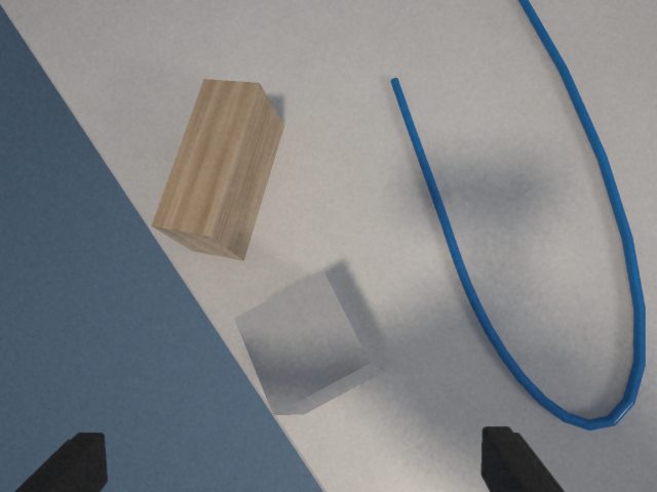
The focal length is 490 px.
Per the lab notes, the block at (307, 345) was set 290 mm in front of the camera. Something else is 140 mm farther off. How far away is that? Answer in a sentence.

That would be 430 mm.

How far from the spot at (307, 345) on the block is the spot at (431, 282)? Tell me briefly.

Straight line: 109 mm.

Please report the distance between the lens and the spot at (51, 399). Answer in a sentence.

The depth is 1753 mm.

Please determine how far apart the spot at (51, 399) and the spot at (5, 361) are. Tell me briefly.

Straight line: 272 mm.

